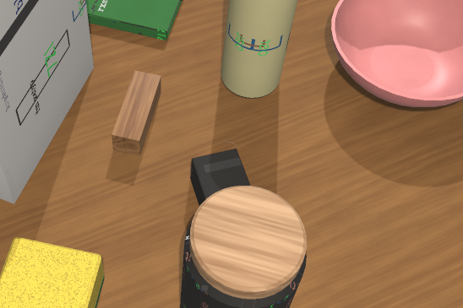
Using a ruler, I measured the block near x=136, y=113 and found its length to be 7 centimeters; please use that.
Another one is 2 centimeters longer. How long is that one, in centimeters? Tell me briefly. Going by the figure you gave, it's 9 centimeters.
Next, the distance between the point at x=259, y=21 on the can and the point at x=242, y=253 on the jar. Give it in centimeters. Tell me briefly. I get 20.4 centimeters.
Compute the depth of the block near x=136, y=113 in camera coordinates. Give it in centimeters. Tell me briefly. 56.9 centimeters from the camera.
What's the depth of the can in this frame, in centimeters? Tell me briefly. That's 52.2 centimeters.
